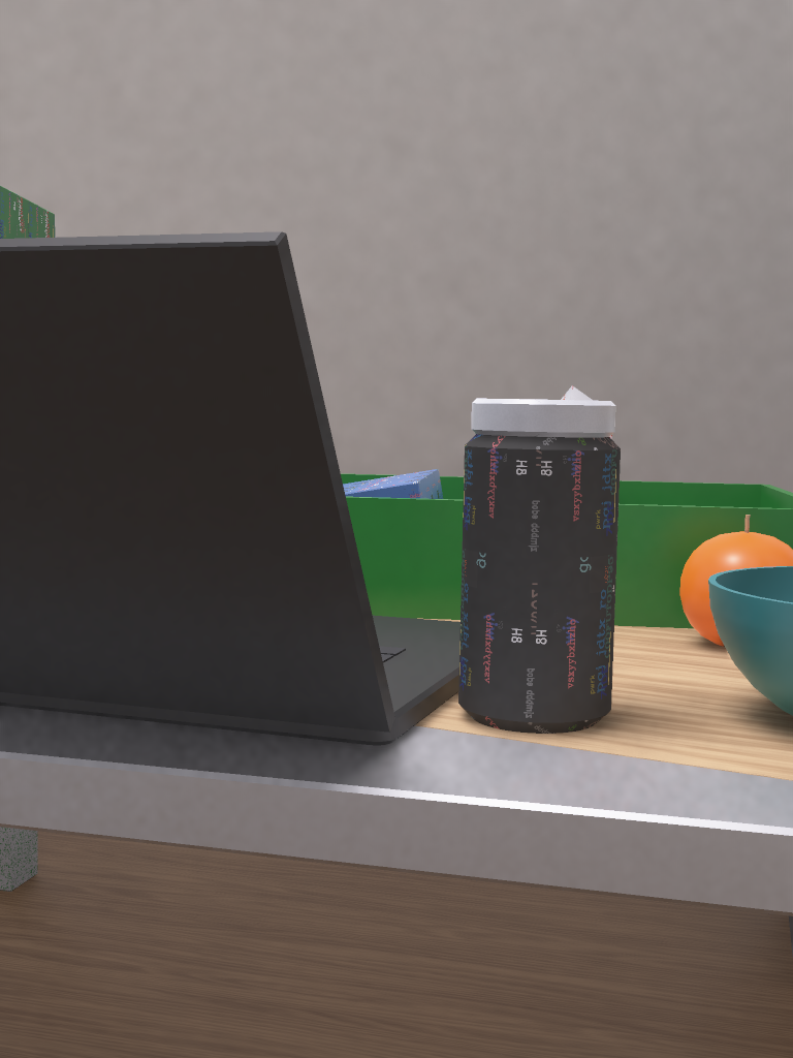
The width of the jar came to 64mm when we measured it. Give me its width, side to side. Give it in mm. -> 64
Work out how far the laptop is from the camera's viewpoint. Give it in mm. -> 458
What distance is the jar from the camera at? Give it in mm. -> 522
